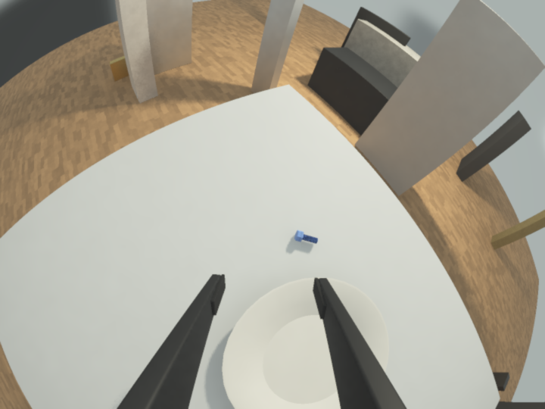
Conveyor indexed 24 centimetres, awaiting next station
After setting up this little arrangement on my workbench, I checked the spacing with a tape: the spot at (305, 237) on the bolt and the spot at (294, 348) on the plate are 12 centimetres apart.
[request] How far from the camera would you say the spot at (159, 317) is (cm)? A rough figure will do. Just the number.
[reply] 17
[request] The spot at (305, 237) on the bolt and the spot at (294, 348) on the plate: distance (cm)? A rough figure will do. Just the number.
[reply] 12
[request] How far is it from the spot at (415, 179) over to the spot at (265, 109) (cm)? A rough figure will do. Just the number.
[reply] 130
